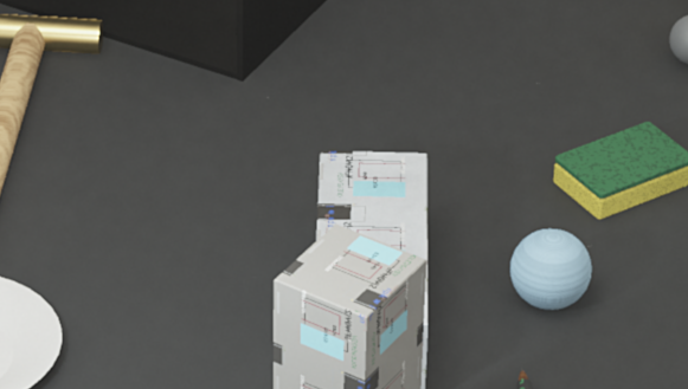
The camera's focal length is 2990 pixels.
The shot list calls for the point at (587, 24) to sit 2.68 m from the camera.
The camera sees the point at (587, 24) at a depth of 2.42 m.
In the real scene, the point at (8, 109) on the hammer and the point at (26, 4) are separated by 0.18 m, point to point.
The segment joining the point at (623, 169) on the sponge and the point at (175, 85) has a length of 0.37 m.
